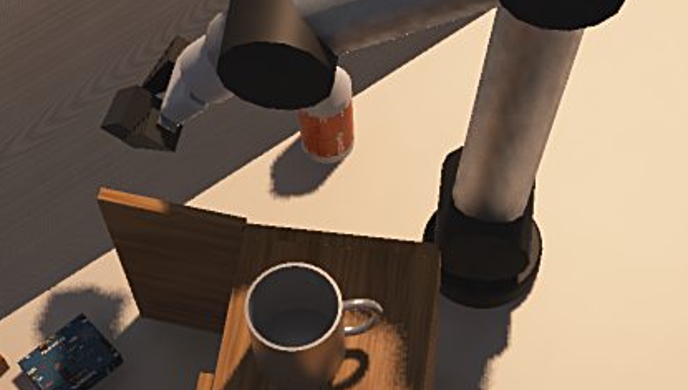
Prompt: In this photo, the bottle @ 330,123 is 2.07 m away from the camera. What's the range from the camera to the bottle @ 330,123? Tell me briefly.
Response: Based on your figure, 2.07 m.

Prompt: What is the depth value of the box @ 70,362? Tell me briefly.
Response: The depth is 1.98 m.

